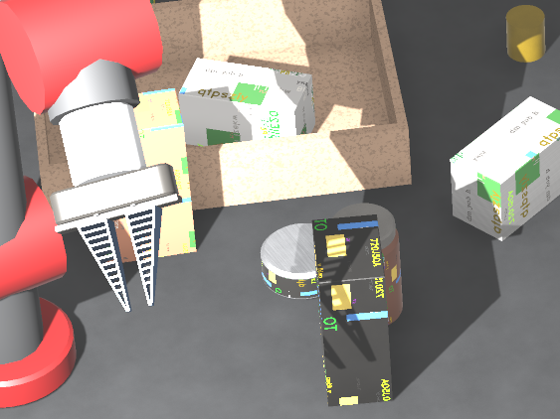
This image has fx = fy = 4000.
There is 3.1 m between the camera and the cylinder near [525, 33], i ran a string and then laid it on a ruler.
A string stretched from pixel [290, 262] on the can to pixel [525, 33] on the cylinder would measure 0.3 m.
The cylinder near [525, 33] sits 3.1 m from the camera.
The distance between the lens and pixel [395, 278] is 2.9 m.
